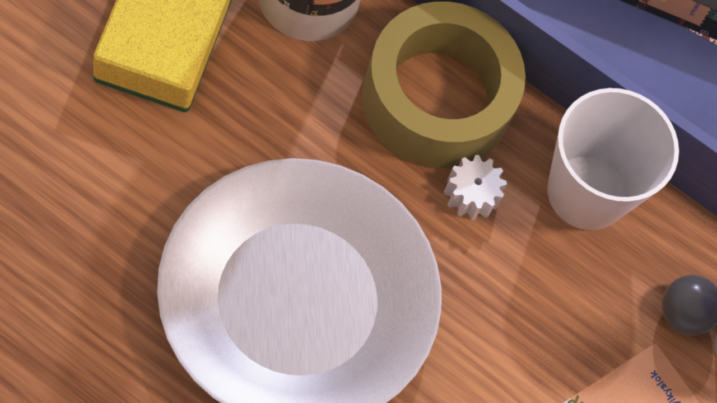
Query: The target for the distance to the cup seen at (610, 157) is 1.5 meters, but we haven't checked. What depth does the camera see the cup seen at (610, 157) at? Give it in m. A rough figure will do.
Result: Approximately 1.4 meters
